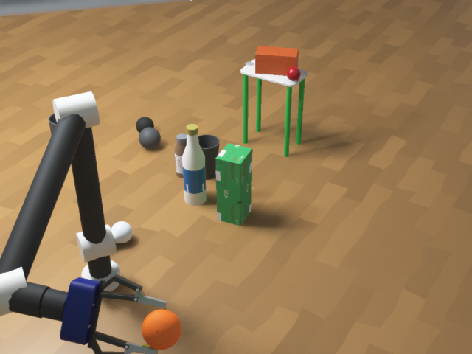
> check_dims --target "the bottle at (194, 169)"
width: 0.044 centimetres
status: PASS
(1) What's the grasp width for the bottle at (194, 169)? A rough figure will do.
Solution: It looks closer to 6 centimetres, so I'd double-check that 0.044 centimetres.
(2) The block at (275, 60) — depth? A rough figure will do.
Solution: about 189 centimetres
